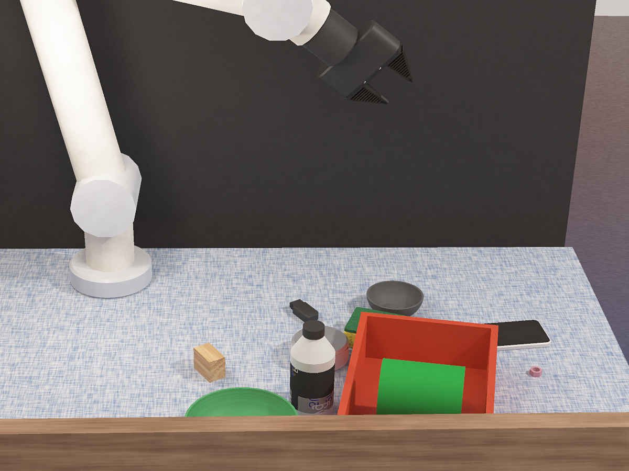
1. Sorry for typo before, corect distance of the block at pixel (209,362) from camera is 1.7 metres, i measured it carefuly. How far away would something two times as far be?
3.4 metres
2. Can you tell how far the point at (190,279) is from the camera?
1.95 metres
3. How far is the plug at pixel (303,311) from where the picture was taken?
1.85 metres
